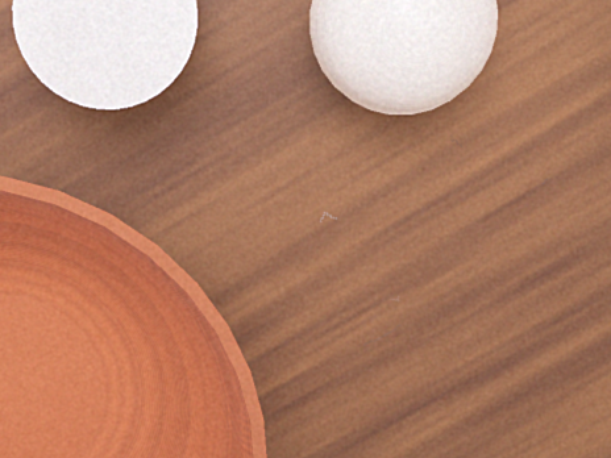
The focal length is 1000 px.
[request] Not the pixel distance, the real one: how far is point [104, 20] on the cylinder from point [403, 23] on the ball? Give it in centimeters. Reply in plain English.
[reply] roughly 6.5 centimeters
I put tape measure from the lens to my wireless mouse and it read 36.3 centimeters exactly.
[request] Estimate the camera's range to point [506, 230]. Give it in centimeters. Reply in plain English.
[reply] 27.2 centimeters from the camera.
